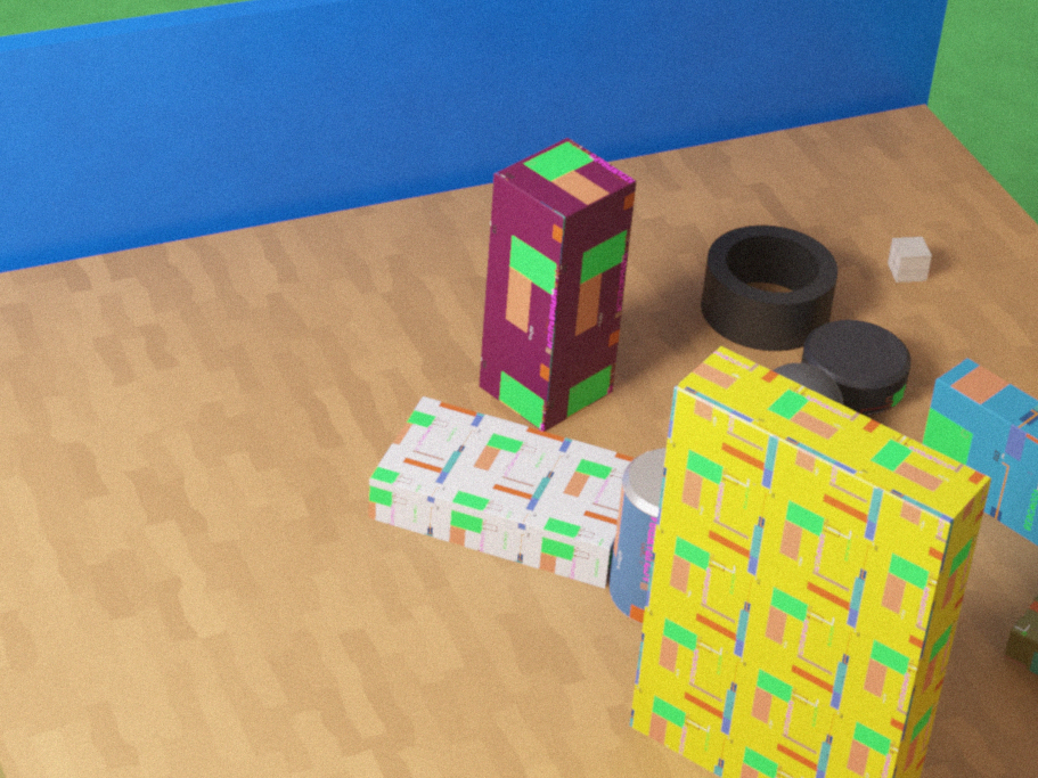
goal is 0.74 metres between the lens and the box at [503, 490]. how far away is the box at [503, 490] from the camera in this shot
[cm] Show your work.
Real size ≈ 17.5 cm
Opposite edges: (385, 454), (616, 522)
Size in the image = sqrt((616 - 385)^2 + (522 - 454)^2) = 241 px
Focal length ≈ 2540 px
Distance from the camera = focal length * real size / size in the image = 2540 * 17.5 / 241 = 184.4 cm
